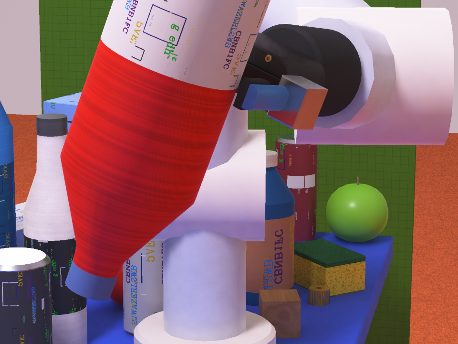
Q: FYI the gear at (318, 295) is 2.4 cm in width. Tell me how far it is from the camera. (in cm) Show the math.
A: True span = 2.4 cm (as stated)
Opposite edges: (307, 295), (329, 295)
Apparent span = 329 − 307 = 22 px
Focal length ≈ 1400 px
Depth = focal length × true span ÷ apparent span = 1400 × 2.4 ÷ 22 = 152.7 cm
